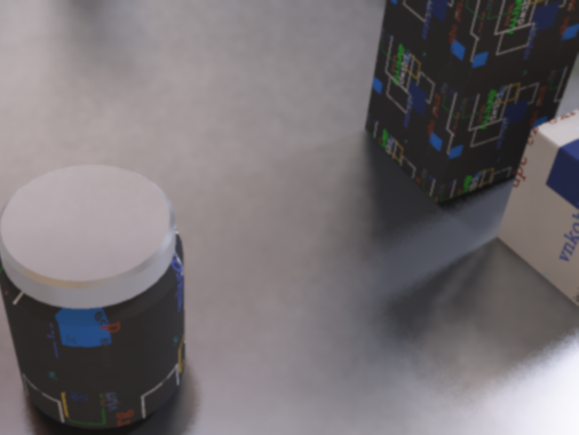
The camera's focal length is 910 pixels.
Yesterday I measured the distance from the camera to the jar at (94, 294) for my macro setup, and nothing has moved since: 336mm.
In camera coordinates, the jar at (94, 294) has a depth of 336mm.
